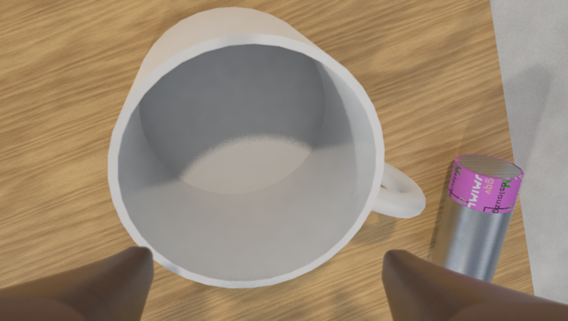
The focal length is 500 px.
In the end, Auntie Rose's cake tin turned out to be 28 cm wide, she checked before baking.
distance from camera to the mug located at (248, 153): 24 cm
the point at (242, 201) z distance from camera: 23.9 cm
